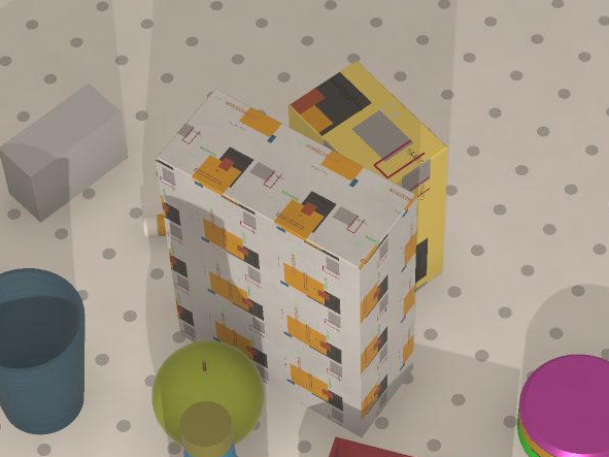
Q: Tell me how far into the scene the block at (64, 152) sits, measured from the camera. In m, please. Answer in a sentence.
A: In camera coordinates, the block at (64, 152) has a depth of 1.61 meters.
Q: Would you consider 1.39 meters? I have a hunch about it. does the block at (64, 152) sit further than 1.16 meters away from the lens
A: yes
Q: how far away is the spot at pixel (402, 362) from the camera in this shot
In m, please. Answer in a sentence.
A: Along the camera's viewing axis, the spot at pixel (402, 362) is 1.54 meters out.
